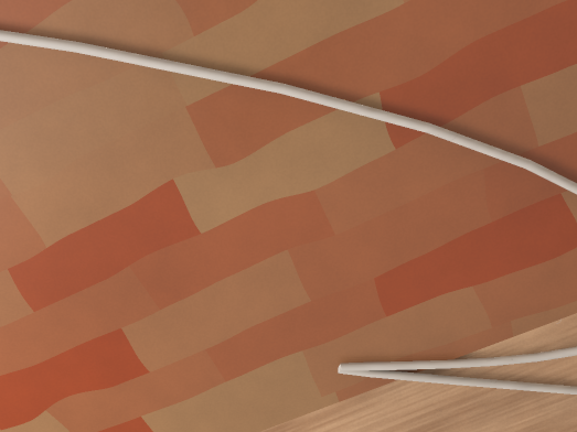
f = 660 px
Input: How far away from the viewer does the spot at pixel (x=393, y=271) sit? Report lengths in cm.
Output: 24.3
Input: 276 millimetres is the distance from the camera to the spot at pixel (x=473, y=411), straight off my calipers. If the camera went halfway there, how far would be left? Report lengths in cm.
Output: 13.8
